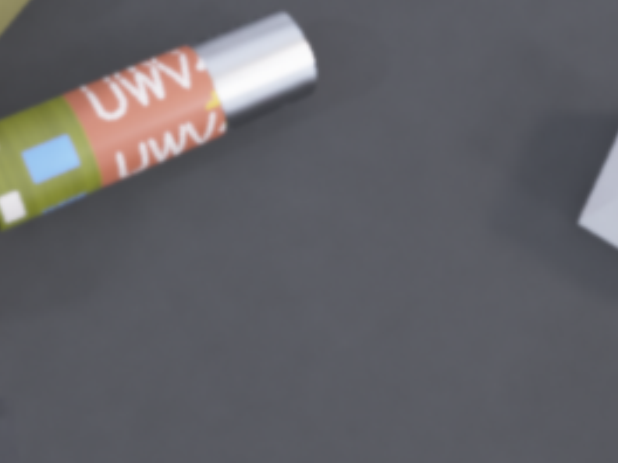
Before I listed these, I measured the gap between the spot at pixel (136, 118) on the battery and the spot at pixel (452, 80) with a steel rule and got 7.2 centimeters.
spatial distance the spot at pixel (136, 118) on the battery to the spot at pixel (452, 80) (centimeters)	7.2
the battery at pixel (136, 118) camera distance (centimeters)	20.3
